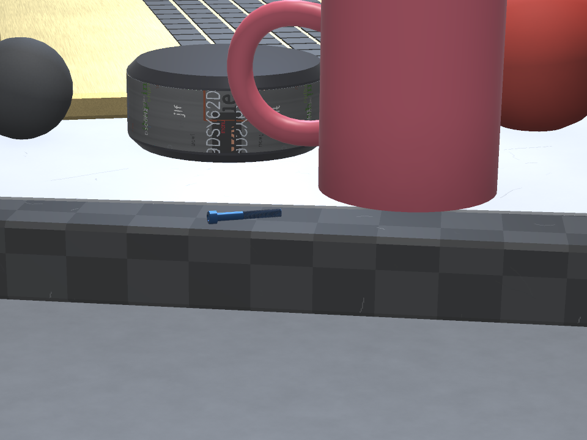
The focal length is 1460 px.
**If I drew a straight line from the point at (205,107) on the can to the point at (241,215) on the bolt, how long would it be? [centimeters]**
8.2

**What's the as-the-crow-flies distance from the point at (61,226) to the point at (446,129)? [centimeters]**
13.8

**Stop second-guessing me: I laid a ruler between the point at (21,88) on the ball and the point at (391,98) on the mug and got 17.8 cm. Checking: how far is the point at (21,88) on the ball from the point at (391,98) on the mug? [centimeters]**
17.8

